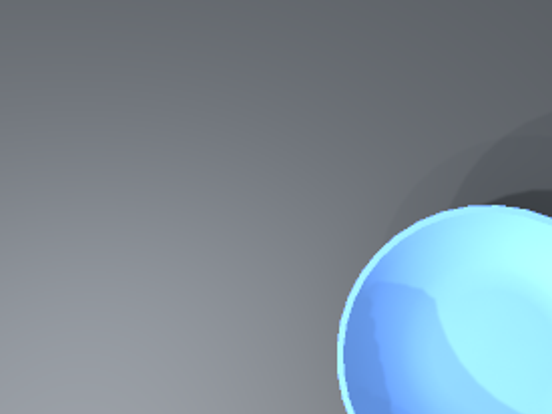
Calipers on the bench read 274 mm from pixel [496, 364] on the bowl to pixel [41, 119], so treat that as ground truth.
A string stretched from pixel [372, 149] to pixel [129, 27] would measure 148 mm.
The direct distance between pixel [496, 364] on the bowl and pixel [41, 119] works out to 274 mm.
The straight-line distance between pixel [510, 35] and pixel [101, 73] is 215 mm.
